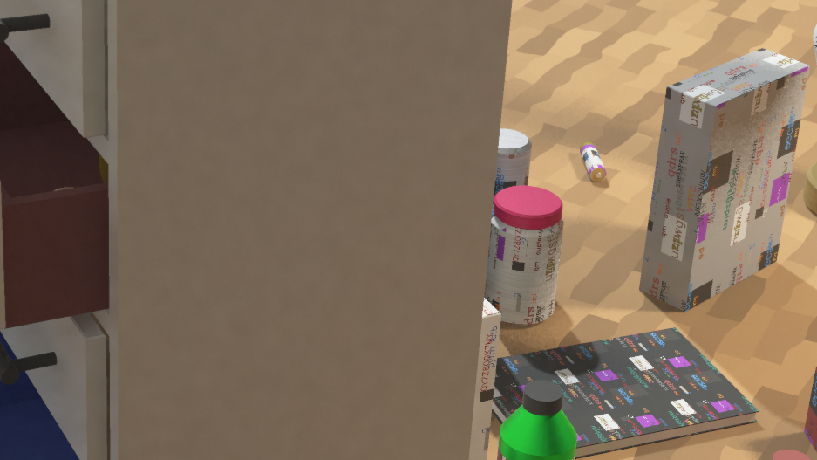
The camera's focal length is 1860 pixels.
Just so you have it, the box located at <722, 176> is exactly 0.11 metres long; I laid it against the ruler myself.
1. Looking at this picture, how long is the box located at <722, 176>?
Along its longest axis, the box located at <722, 176> measures 0.11 metres.
